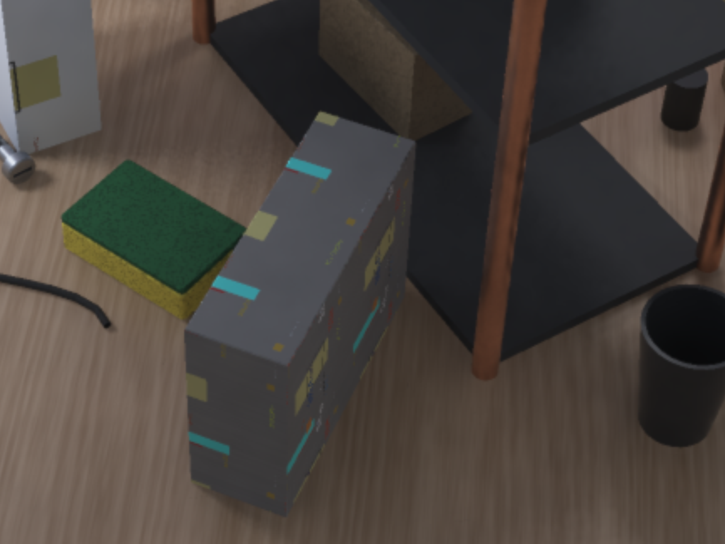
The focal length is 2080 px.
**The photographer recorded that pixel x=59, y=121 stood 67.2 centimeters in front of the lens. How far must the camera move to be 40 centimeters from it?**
27.2 centimeters.

